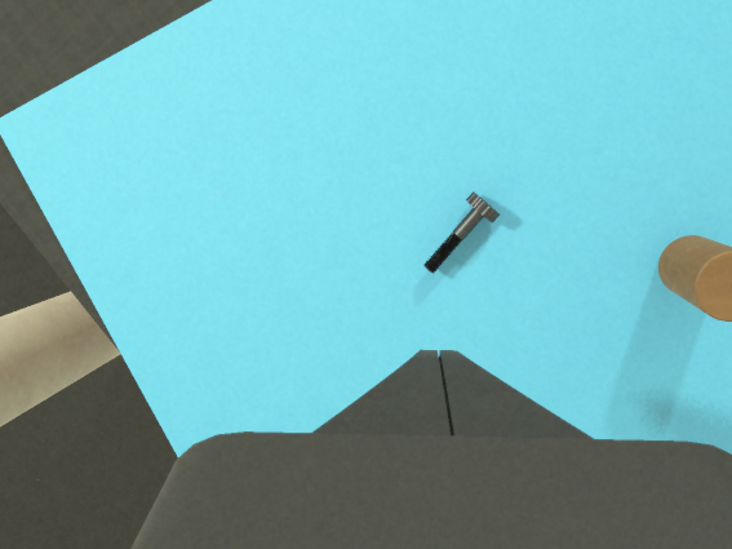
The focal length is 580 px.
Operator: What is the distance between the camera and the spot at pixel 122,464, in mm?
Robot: 1125
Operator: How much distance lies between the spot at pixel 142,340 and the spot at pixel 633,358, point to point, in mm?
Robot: 219
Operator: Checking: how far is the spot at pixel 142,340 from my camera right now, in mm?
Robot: 273
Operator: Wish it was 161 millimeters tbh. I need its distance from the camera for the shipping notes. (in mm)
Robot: 273
